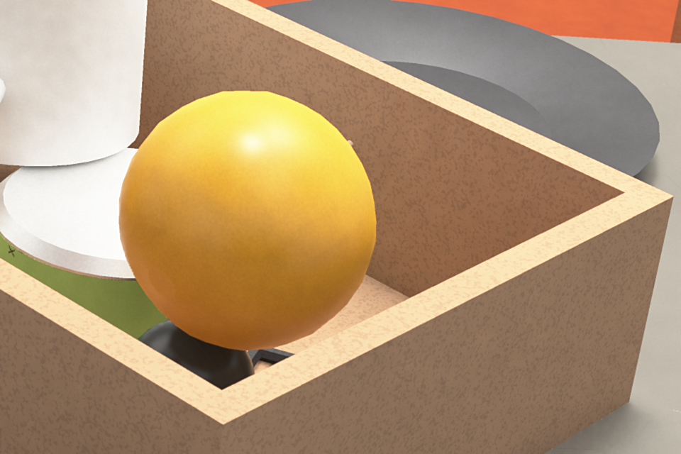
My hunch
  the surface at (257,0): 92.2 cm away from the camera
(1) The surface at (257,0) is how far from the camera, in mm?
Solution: 2565 mm.
